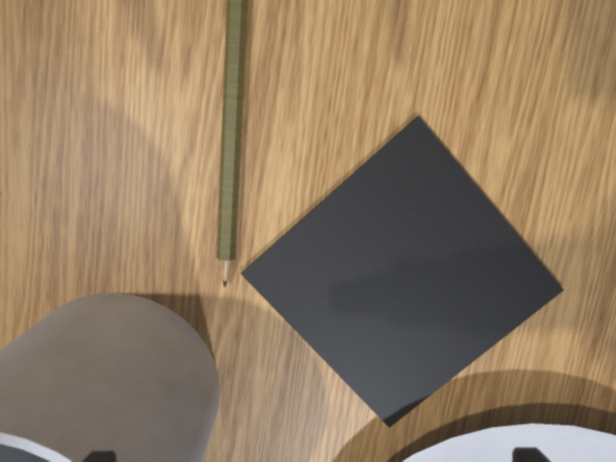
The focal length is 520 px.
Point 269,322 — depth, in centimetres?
22.4 centimeters
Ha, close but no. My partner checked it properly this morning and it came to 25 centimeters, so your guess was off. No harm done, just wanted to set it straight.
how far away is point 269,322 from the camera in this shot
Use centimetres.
25 centimeters
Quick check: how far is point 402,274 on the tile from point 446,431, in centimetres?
8.8 centimeters
